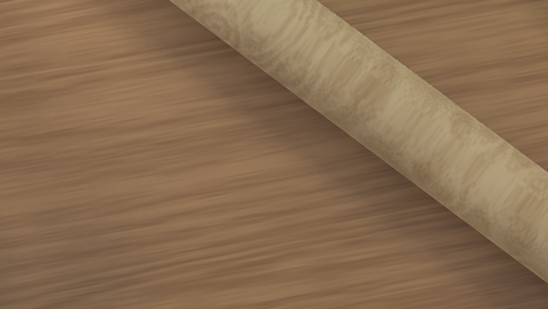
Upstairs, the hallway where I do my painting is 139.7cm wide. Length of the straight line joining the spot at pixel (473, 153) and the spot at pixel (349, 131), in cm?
I'd say 3.6cm.
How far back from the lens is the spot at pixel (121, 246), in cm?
73.3cm from the camera.
